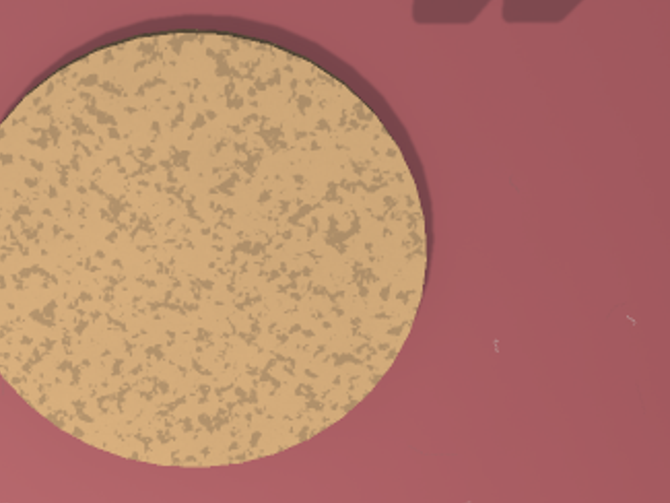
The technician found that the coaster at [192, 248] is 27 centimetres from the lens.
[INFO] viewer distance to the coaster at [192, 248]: 27 centimetres
